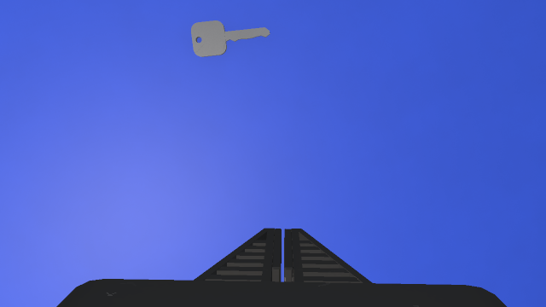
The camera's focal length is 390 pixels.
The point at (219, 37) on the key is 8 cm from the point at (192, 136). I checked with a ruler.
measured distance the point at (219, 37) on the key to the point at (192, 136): 8 cm
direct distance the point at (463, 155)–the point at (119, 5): 29 cm
